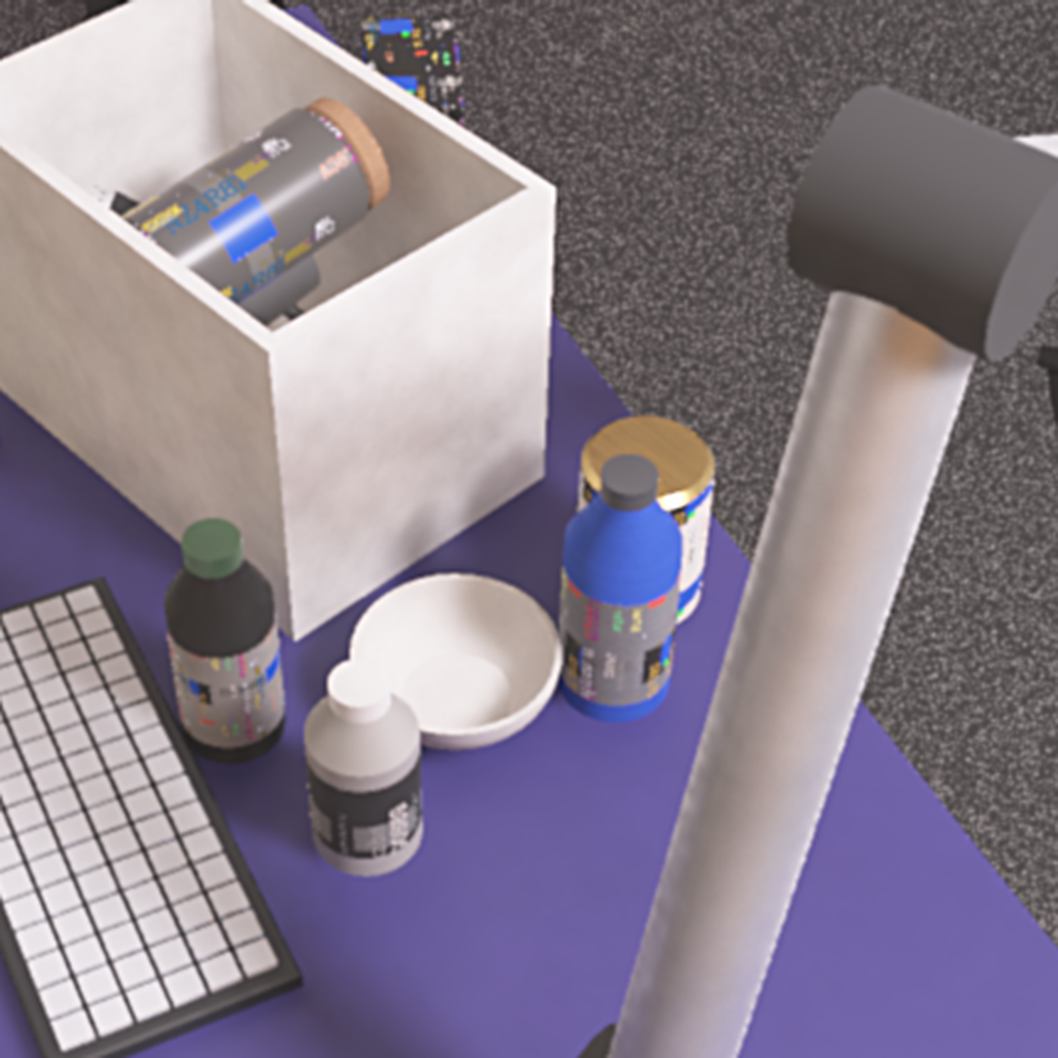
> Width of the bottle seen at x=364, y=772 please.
Approx. 5.5 cm.
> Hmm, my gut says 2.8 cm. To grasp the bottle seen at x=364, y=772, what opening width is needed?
Approx. 5.5 cm.
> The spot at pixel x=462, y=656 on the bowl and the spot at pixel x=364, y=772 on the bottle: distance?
Approx. 17.5 cm.
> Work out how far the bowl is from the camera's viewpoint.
Approx. 121.6 cm.
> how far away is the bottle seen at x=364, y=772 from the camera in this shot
Approx. 105.4 cm.
